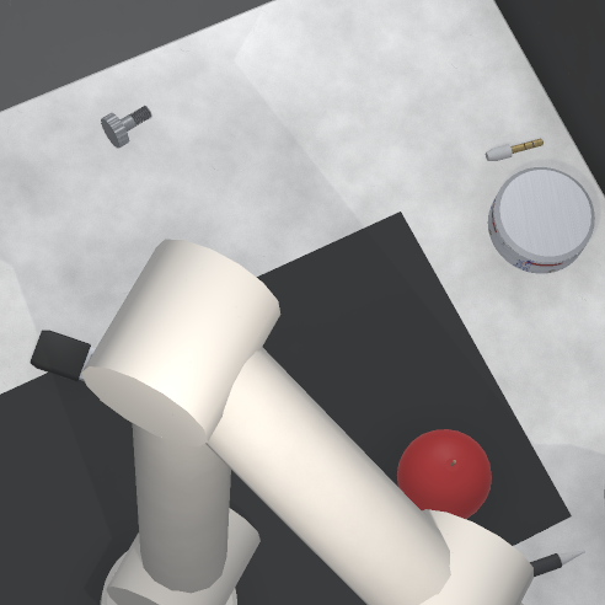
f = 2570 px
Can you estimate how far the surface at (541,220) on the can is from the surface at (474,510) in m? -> 0.26
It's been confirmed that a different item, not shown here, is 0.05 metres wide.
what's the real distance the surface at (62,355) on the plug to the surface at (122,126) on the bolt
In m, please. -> 0.2
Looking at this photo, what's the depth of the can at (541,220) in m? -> 2.12
